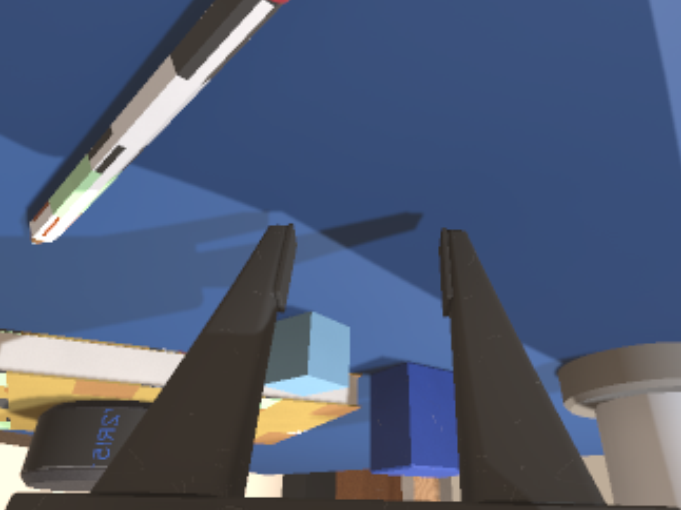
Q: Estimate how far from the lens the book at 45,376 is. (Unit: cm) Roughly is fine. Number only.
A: 25
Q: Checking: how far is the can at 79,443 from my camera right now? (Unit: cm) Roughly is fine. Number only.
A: 27
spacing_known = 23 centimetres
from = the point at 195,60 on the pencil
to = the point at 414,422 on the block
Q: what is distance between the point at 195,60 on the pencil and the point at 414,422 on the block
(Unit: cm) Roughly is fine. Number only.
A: 23
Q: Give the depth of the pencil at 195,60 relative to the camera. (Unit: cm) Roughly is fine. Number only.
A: 9
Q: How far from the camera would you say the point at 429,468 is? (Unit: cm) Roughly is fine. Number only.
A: 28
